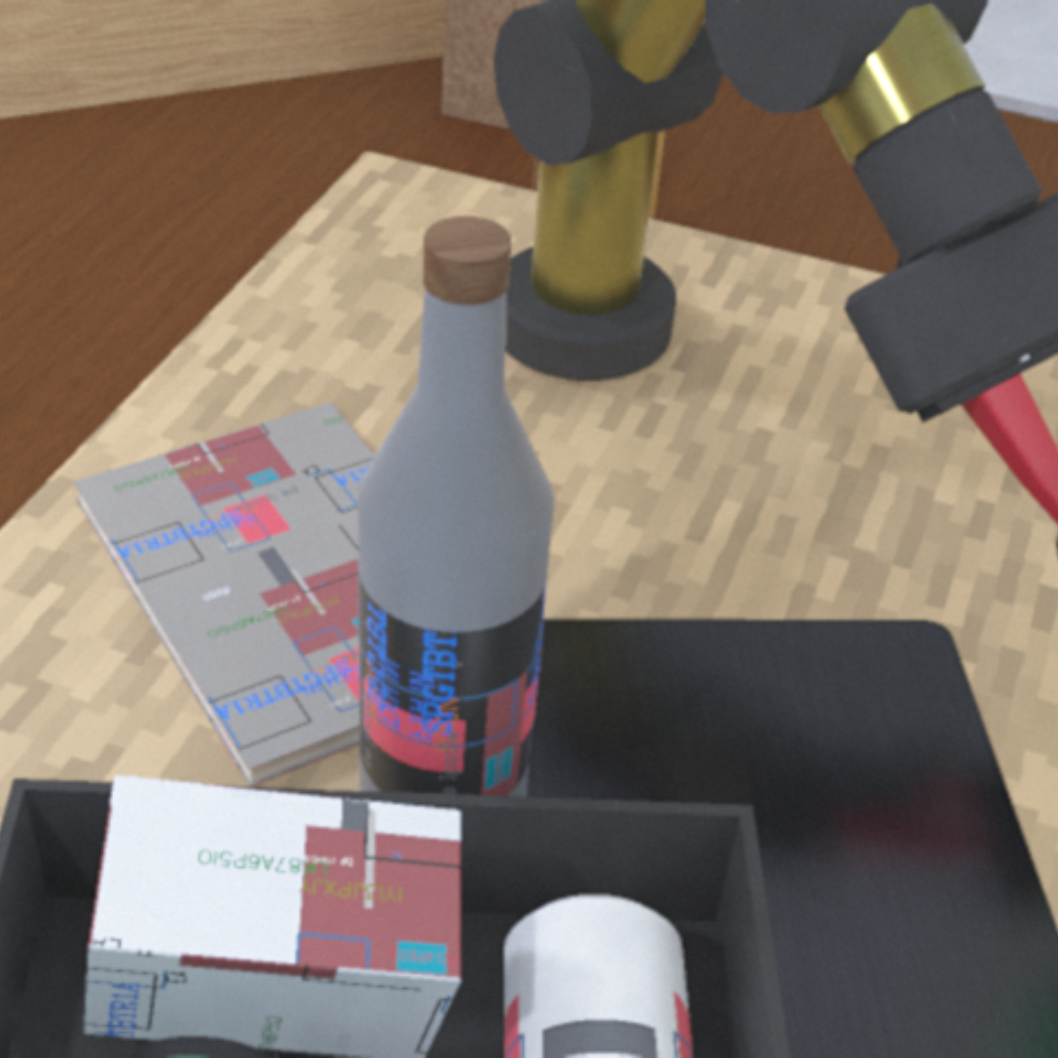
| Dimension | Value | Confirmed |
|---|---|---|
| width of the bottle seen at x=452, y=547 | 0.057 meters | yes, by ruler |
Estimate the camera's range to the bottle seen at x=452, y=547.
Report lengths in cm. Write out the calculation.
Actual span = 5.7 cm (from the question)
Edges: (357, 501), (551, 508)
Apparent span = √((551 − 357)² + (508 − 501)²) = 194 px
Focal length ≈ 1650 px
Distance = focal length × actual span / apparent span = 1650 × 5.7 / 194 = 48.5 cm
